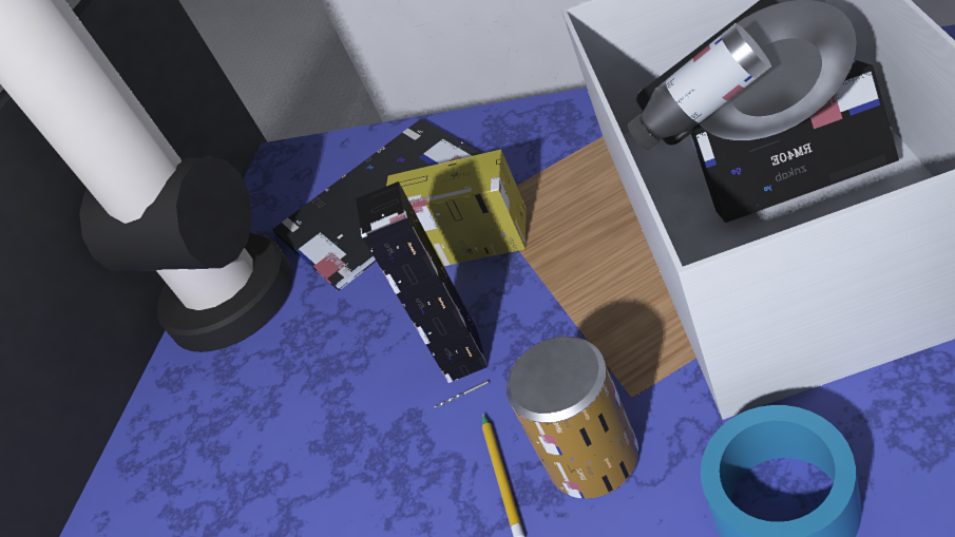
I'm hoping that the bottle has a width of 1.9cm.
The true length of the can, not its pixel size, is 12.5cm.
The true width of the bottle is 4.6cm.
